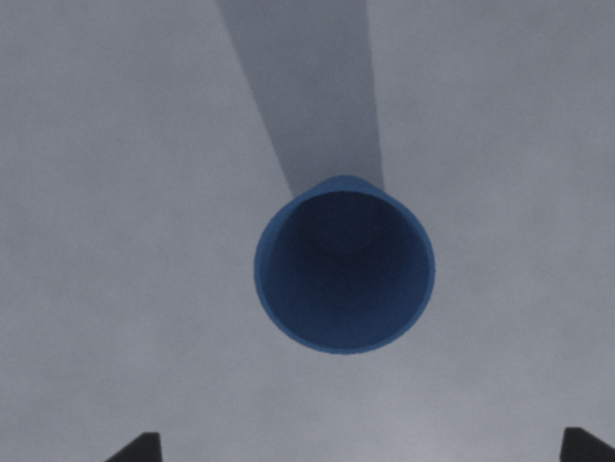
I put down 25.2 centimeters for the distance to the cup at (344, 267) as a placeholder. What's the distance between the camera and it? 28.4 centimeters
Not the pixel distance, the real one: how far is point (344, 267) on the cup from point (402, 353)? 9.8 centimeters
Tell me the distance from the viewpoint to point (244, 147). 28.9 centimeters
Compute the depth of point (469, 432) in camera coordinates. 34.4 centimeters
